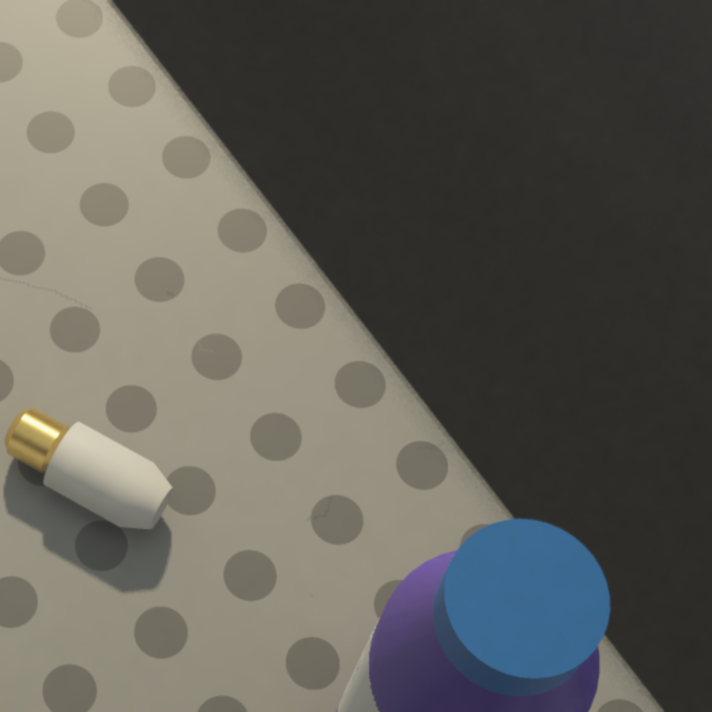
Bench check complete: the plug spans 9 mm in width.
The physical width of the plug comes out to 9 mm.
